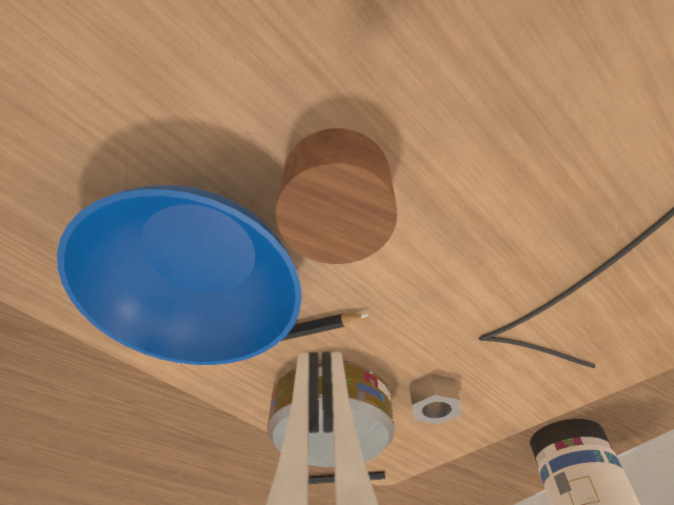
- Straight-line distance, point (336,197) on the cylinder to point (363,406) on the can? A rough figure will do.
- 15 centimeters
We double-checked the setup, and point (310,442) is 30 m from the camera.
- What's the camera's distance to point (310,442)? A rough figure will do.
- 30 m can't be right. It looks like about 30 centimeters.
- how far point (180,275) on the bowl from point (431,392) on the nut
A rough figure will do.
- 18 centimeters
